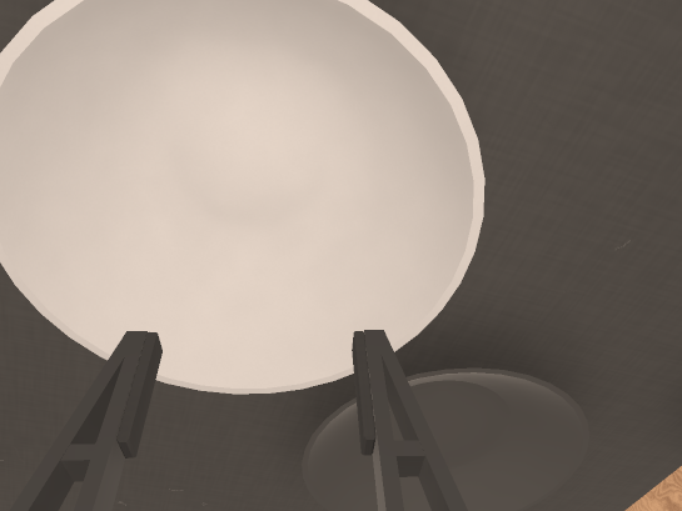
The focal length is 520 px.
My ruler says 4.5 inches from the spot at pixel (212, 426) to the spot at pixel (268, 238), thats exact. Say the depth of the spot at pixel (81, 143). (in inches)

5.4 inches

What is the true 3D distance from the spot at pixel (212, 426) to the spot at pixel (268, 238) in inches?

4.5 inches

